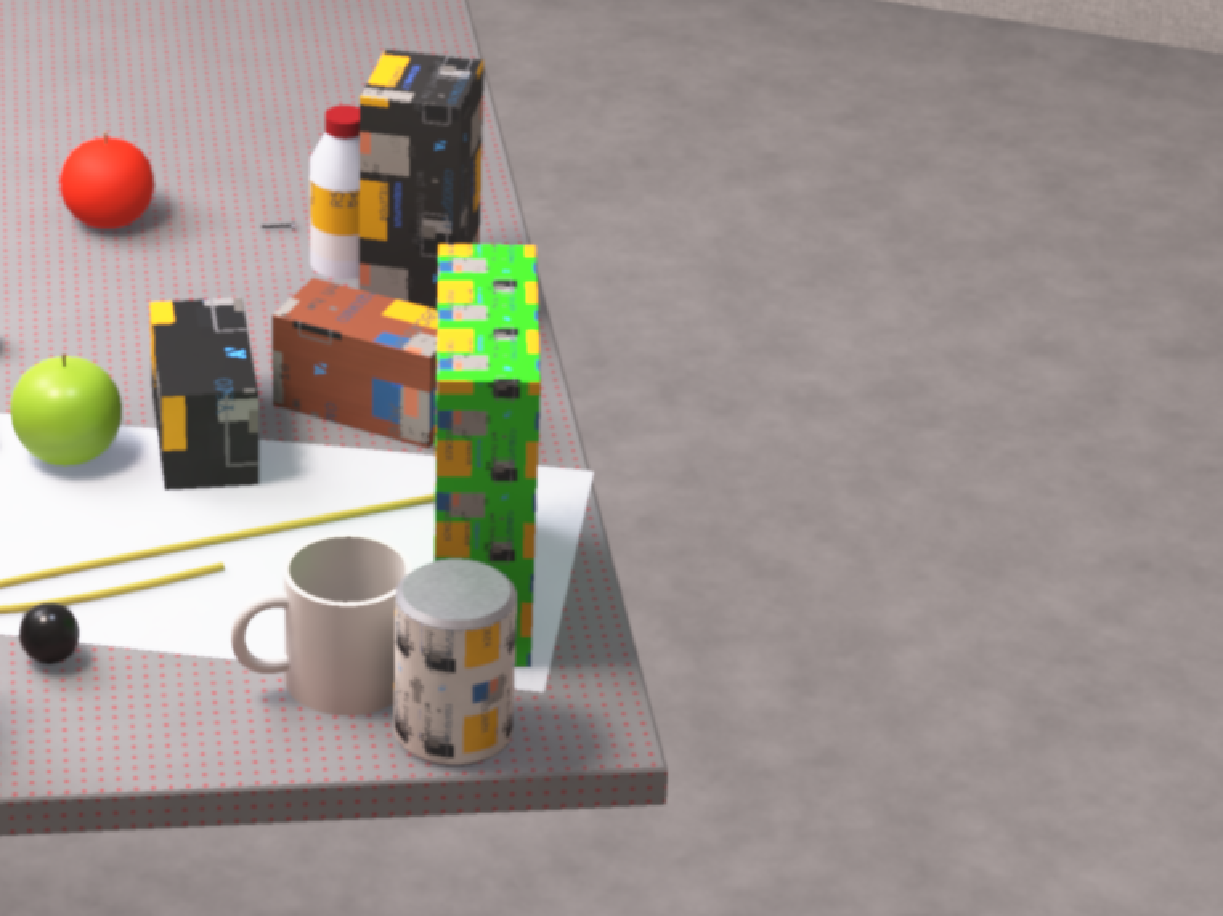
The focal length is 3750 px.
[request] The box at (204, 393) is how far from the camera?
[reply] 2.55 m
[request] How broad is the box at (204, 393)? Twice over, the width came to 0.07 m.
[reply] 0.07 m
